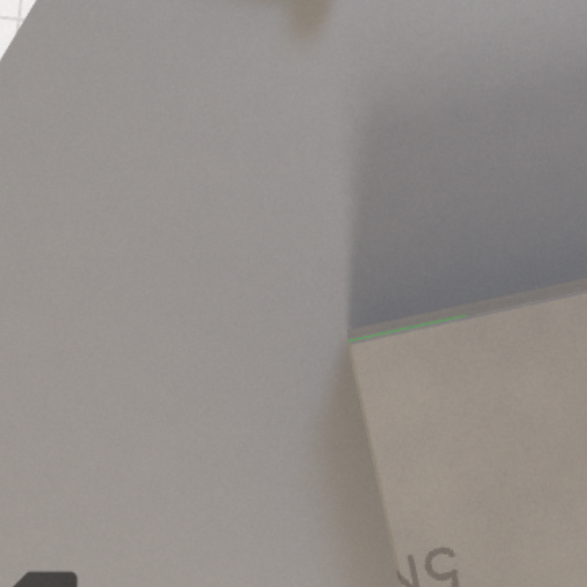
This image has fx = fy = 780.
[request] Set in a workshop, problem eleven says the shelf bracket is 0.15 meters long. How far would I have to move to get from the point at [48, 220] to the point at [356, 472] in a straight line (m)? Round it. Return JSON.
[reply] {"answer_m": 0.11}
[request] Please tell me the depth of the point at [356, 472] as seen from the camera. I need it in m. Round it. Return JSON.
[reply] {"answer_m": 0.22}
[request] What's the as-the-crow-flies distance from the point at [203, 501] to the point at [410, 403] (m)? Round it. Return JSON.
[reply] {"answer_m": 0.07}
